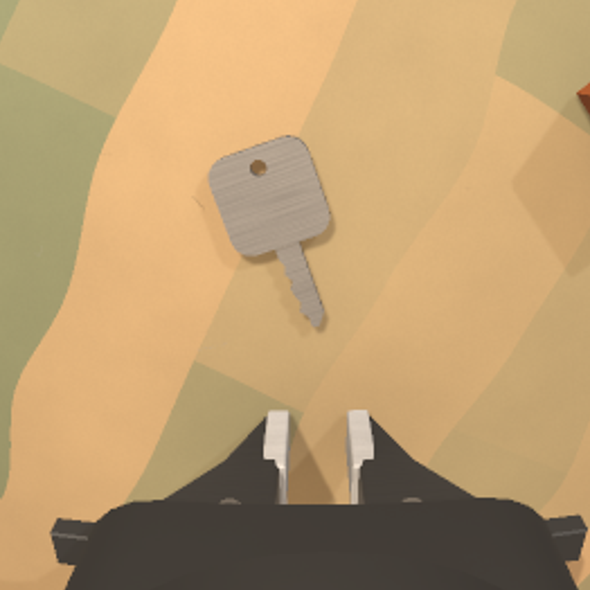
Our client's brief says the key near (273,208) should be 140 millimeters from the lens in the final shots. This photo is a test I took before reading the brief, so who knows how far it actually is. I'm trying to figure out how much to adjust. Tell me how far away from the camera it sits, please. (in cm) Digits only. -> 15
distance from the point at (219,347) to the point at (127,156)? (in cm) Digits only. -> 5.4
